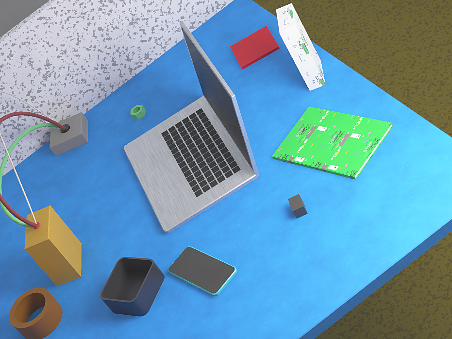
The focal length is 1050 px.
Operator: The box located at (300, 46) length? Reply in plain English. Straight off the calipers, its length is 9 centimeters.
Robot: According to the information above, 9 centimeters.
